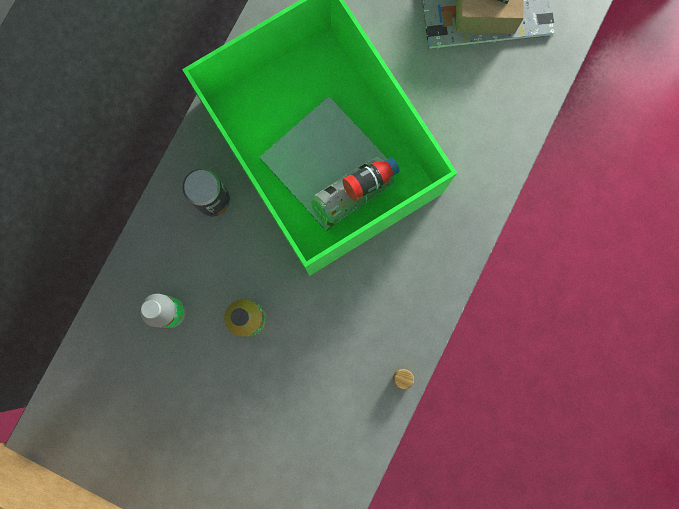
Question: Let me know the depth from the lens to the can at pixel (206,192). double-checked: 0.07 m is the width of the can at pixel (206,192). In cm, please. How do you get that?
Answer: Physical span = 7.0 cm (from the question)
Edges: (193, 205), (219, 179)
Span in the image = √((219 − 193)² + (205 − 179)²) = 37 px
Focal length ≈ 720 px
Depth = focal length × physical span / span in the image = 720 × 7.0 / 37 = 136.2 cm
